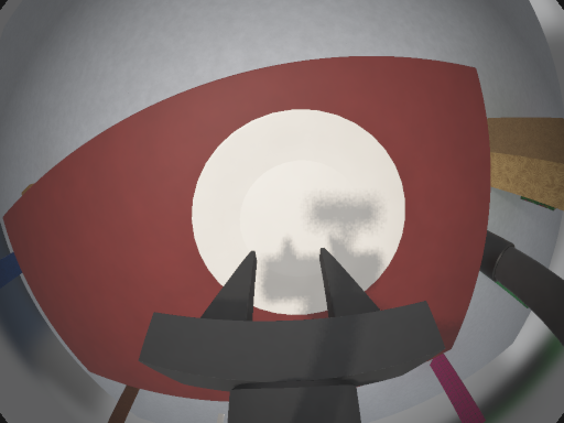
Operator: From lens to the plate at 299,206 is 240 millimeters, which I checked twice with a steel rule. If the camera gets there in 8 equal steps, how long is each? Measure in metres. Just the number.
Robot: 0.03
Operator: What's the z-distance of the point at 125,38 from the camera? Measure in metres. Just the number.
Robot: 0.857
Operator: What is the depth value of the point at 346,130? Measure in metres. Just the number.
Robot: 0.205
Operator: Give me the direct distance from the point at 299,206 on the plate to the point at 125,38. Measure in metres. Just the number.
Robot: 1.745
